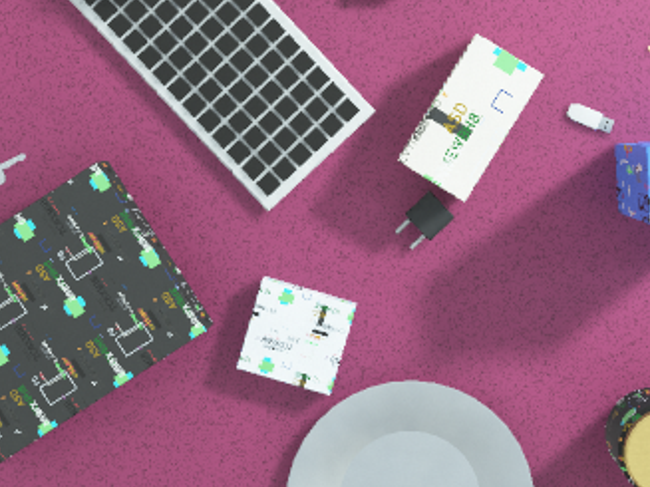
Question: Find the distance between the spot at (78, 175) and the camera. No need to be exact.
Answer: 1.4 m.

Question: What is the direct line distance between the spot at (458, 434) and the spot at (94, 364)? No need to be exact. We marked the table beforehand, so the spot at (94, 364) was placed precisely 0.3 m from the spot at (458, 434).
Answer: 0.3 m.

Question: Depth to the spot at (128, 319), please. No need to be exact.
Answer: 1.3 m.

